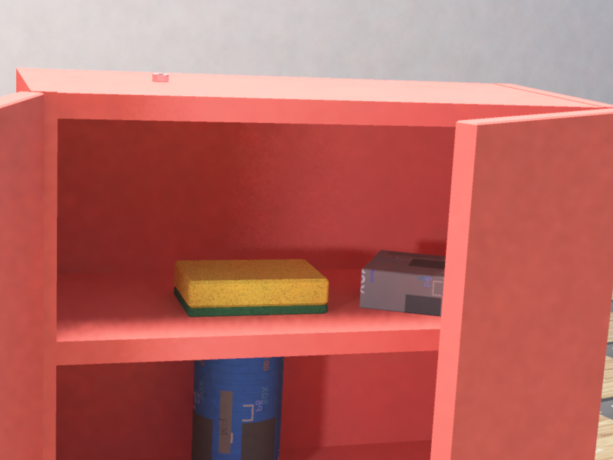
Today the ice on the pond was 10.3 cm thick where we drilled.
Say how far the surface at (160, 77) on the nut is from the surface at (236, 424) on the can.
25.3 cm
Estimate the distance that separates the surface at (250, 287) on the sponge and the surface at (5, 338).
20.1 cm
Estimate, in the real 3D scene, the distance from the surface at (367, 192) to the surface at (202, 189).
13.2 cm
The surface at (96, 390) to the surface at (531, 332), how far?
35.6 cm
